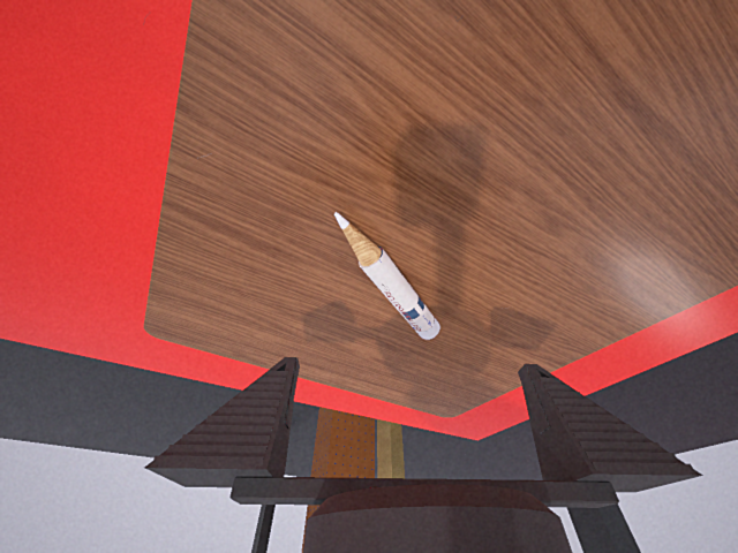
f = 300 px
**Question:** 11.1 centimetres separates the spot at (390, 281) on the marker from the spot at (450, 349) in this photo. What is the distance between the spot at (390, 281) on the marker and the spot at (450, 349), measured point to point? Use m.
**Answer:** 0.111 metres

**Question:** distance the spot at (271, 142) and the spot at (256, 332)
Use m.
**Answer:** 0.15 metres

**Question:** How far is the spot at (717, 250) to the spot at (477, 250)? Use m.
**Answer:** 0.138 metres

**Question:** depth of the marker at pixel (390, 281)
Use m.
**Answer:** 0.17 metres

